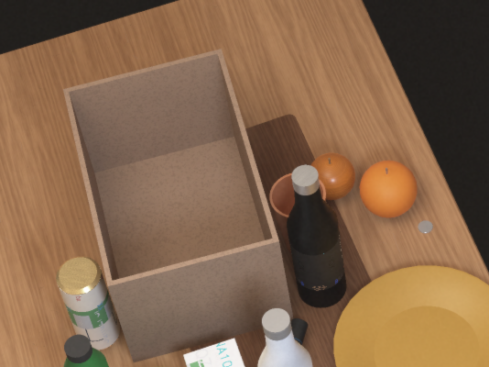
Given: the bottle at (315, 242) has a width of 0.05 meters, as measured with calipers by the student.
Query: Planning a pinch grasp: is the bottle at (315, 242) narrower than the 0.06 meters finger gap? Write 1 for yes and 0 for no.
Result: 1
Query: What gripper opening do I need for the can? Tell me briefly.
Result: 0.04 meters wide.
